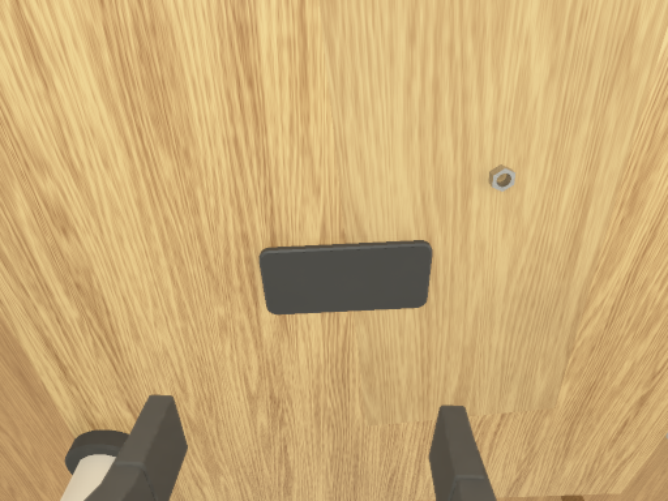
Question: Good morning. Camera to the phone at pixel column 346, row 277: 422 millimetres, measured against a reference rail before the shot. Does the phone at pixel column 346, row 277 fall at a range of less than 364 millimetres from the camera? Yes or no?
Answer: no

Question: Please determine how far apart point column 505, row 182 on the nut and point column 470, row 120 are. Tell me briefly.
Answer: It comes to 68 millimetres.

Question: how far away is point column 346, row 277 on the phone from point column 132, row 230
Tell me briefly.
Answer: It comes to 214 millimetres.

